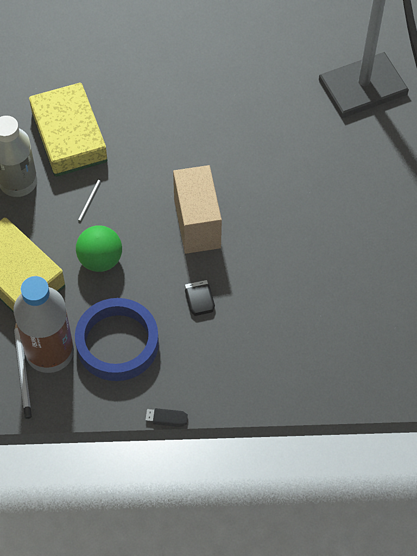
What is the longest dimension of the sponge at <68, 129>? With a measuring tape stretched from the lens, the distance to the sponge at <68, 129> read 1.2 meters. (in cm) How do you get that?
Depth = 120.0 cm (as stated)
Opposite edges: (54, 90), (82, 168)
Size in the image = √((82 - 54)² + (168 - 90)²) = 83 px
Focal length ≈ 1260 px
Physical size = depth × size in the image / focal length = 120.0 × 83 / 1260 = 7.9 cm
